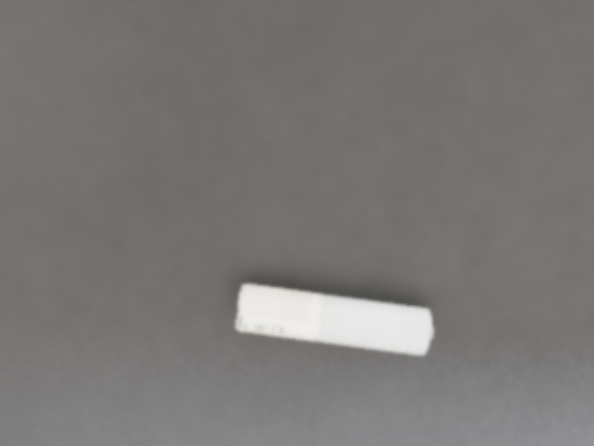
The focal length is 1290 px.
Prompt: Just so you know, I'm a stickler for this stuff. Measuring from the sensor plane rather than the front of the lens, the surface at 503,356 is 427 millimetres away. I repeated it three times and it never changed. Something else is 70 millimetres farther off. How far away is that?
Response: 497 millimetres

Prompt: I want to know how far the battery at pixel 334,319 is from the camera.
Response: 407 millimetres

